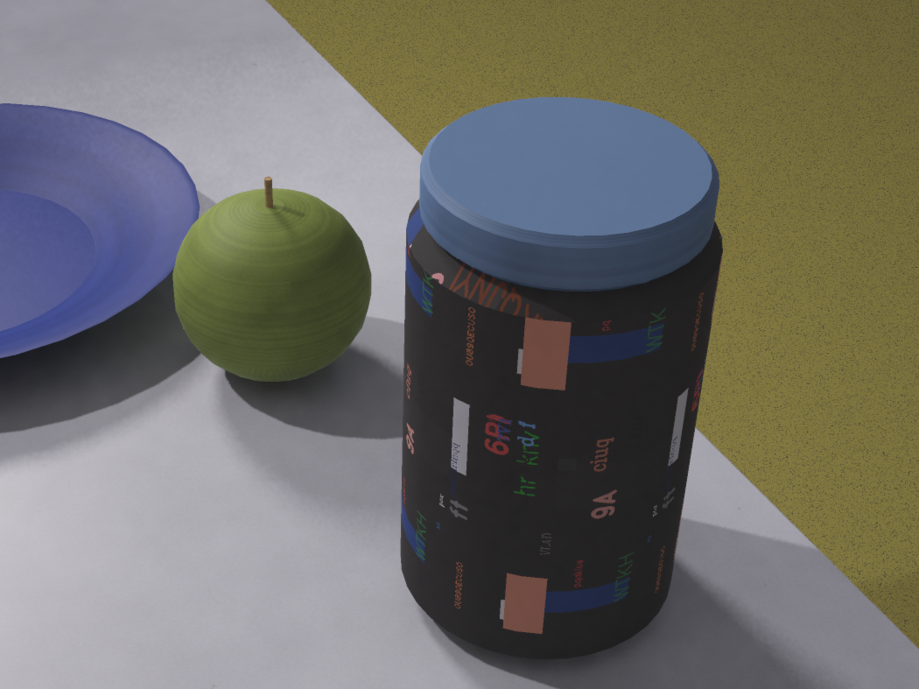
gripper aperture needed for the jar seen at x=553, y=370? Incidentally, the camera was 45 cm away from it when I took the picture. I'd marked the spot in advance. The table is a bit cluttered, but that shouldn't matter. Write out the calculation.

Distance = 45.0 cm (as stated)
Edge pixels: (403, 375), (701, 380)
Apparent span = √((701 - 403)² + (380 - 375)²) = 298 px
Focal length ≈ 1580 px
Real span = distance × apparent span / focal length = 45.0 × 298 / 1580 = 8.5 cm
